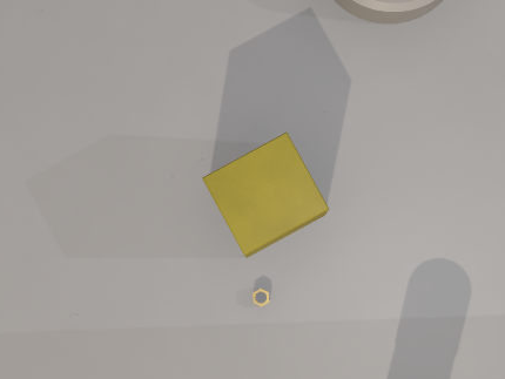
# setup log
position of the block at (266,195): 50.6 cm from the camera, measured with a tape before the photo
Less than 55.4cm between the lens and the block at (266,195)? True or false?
true
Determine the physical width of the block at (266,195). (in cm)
4.6cm wide.
